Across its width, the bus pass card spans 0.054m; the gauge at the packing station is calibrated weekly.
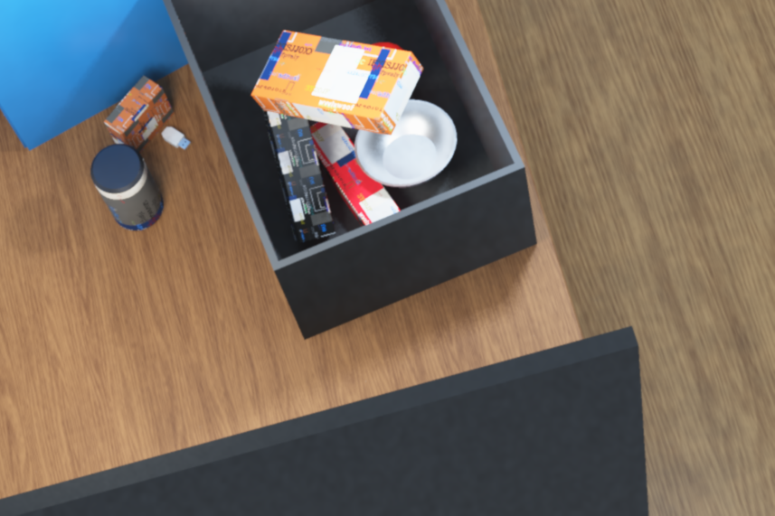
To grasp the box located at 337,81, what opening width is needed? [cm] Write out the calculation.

Depth ≈ 259.1 cm
Edge pixels: (329, 122), (345, 40)
Size in pixels = √((345 − 329)² + (122 − 40)²) = 84 px
Focal length ≈ 2240 px
Actual size = depth × size in pixels ÷ focal length = 259.1 × 84 ÷ 2240 = 9.7 cm
